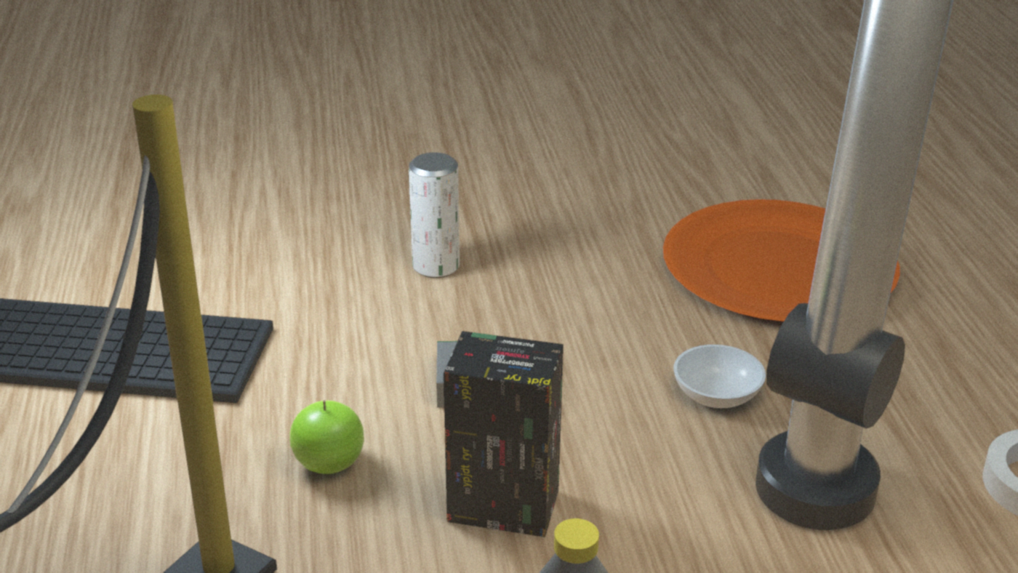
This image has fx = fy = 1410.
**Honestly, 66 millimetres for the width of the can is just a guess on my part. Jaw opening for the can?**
Approximately 51 millimetres.

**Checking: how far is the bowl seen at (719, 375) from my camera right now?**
It's roughly 1410 millimetres from the lens.

